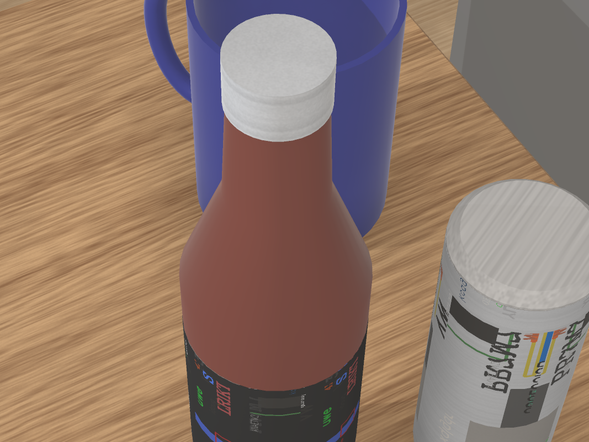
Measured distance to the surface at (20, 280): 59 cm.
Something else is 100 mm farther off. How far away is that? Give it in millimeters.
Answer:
690 mm
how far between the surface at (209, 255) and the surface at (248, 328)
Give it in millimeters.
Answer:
24 mm
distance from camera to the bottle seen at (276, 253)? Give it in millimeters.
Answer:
389 mm
